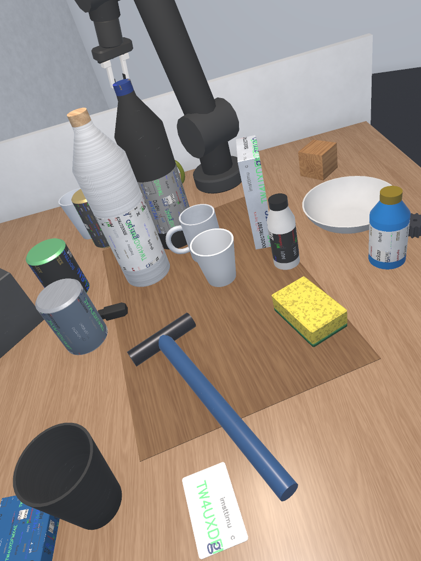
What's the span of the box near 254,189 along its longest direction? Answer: about 19.7 cm
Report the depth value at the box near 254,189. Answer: about 67.3 cm
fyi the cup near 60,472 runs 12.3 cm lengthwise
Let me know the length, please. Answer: 12.3 cm
